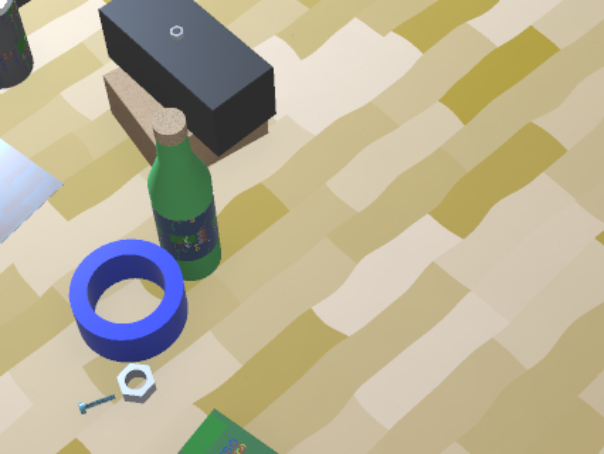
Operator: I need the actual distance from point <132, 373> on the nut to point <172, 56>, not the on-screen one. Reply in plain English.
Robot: My estimate is 31 cm.
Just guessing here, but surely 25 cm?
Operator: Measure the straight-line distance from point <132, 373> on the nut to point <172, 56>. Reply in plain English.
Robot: Approximately 31 cm.
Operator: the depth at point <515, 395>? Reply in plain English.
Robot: About 119 cm.
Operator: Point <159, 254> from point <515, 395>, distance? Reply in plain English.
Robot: 37 cm or so.
